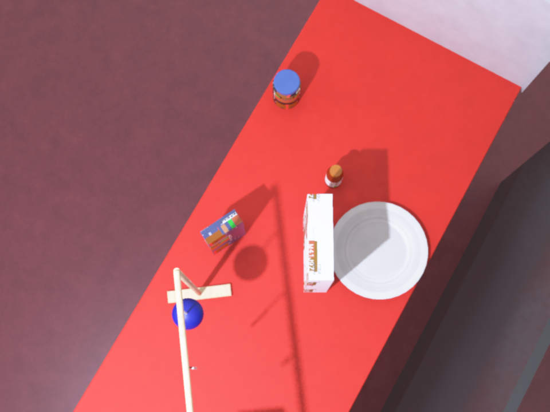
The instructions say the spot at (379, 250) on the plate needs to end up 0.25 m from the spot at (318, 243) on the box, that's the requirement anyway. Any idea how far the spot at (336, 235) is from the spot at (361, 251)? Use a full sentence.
The straight-line distance between the spot at (336, 235) and the spot at (361, 251) is 0.08 m.

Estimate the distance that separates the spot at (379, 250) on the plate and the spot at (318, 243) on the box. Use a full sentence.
The vector from the spot at (379, 250) on the plate to the spot at (318, 243) on the box has a length of 0.33 m.

